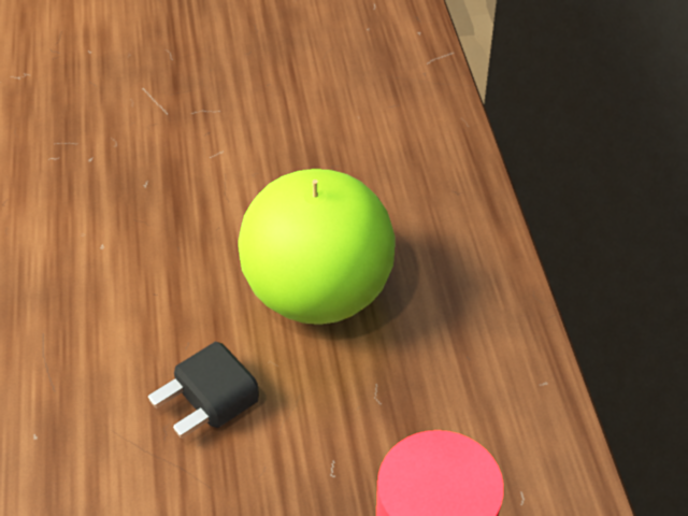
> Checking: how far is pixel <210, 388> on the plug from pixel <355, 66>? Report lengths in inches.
10.8 inches
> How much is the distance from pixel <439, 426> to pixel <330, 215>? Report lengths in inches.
4.6 inches
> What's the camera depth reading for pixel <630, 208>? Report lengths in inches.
51.8 inches
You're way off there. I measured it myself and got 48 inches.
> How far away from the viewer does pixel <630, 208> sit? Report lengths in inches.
48 inches
